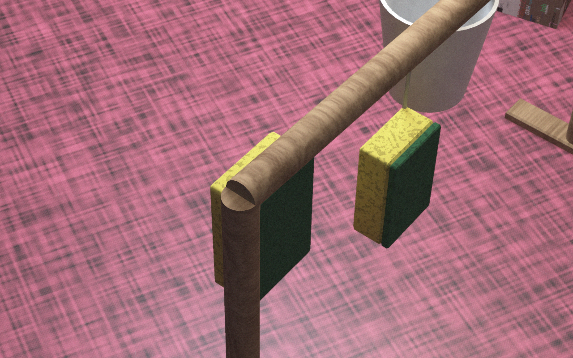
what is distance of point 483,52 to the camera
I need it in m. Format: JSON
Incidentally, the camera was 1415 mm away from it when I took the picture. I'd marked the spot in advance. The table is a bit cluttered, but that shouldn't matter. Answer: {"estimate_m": 1.415}
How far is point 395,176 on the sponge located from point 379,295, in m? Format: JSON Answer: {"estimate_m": 0.346}
